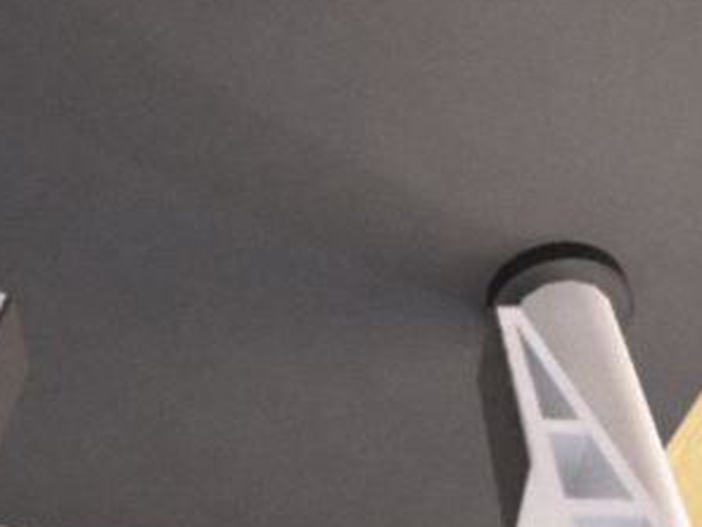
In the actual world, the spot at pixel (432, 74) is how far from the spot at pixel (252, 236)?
153 millimetres
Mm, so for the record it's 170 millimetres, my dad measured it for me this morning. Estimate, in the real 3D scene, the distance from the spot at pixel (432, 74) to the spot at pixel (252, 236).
170 millimetres
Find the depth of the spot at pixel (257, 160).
568 millimetres
